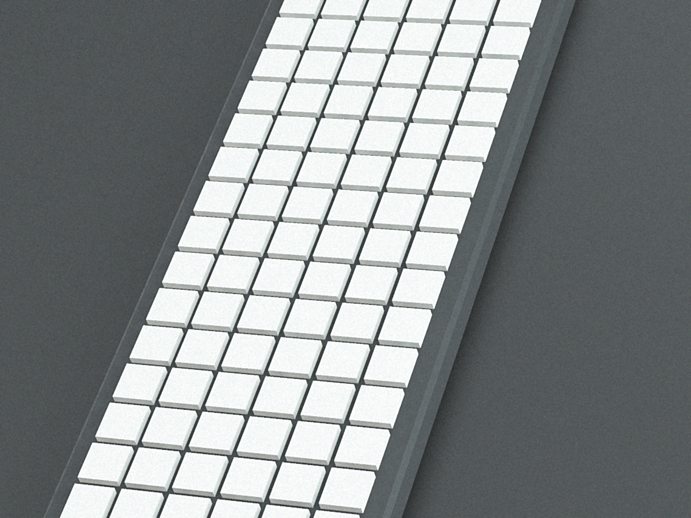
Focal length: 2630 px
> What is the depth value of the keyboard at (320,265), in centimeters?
100.7 centimeters
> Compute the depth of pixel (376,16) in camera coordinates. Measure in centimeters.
109.6 centimeters
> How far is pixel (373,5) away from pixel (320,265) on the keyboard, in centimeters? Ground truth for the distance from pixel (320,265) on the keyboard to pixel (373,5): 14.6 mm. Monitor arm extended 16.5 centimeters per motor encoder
That 14.6 mm doesn't fit this picture. I'd estimate 14.6 centimeters.
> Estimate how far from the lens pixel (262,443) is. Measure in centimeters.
95.3 centimeters
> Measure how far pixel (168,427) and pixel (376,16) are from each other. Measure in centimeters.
22.2 centimeters
